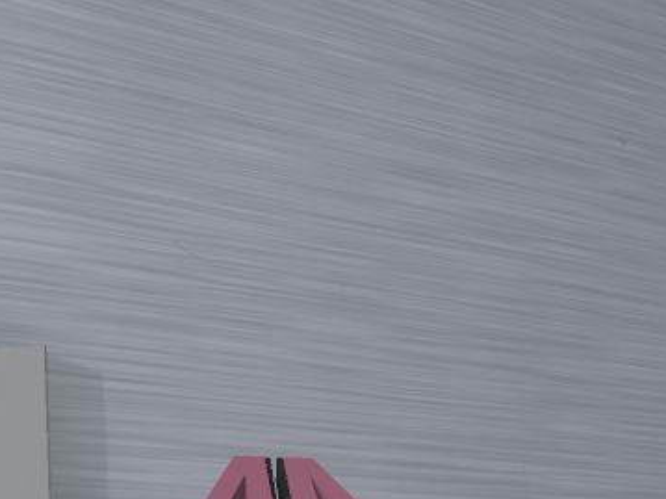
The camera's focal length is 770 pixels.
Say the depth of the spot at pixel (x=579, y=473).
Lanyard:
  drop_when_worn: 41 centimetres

approximately 32.1 centimetres

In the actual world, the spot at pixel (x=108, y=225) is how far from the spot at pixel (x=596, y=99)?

approximately 23.8 centimetres

